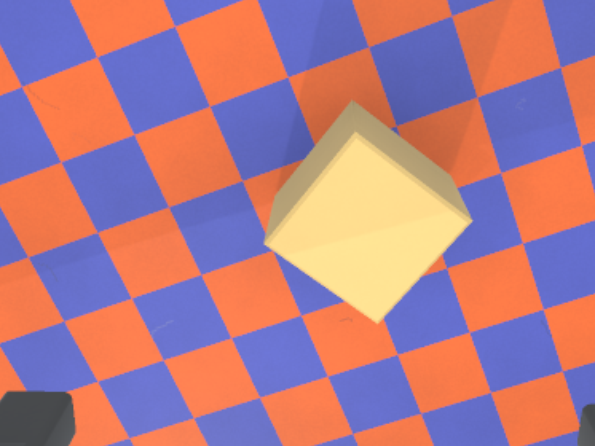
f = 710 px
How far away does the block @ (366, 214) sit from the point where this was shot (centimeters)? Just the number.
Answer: 16.6
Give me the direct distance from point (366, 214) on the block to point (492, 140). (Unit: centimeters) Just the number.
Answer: 5.1
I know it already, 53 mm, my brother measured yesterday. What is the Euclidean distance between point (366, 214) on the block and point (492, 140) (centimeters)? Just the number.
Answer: 5.3
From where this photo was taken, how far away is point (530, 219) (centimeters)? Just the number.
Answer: 21
